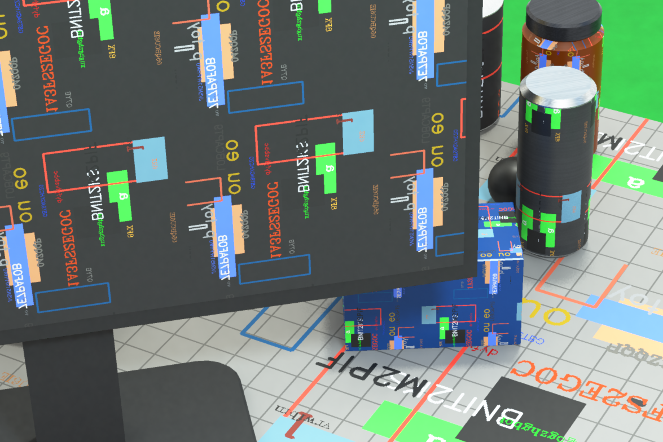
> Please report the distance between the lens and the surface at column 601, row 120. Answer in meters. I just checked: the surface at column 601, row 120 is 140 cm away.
1.4 m
